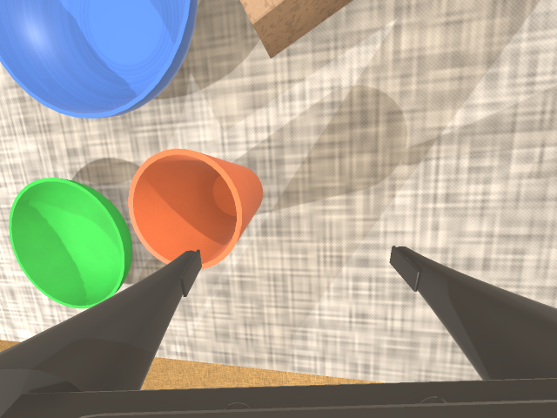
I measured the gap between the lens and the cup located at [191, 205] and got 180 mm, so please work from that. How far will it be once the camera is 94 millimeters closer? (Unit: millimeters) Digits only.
86
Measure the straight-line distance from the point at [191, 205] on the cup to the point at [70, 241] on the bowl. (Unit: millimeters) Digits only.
166
